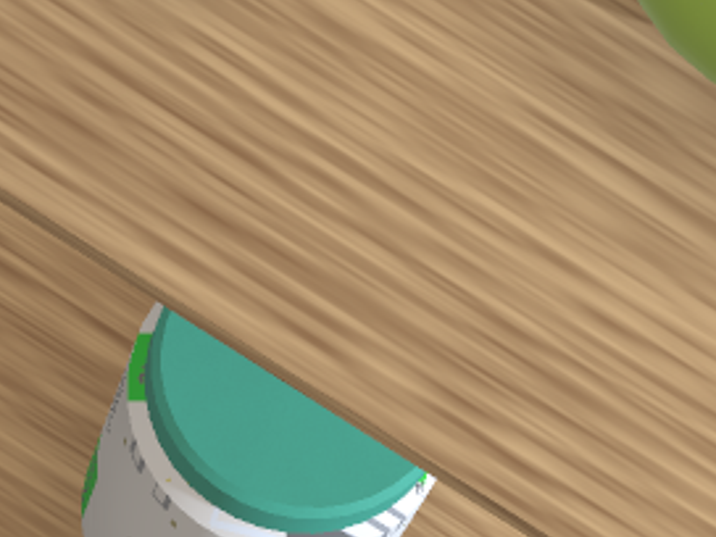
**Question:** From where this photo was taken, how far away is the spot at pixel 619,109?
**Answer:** about 70.3 centimetres

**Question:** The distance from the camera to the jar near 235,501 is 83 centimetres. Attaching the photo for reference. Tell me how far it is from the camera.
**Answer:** 83 centimetres

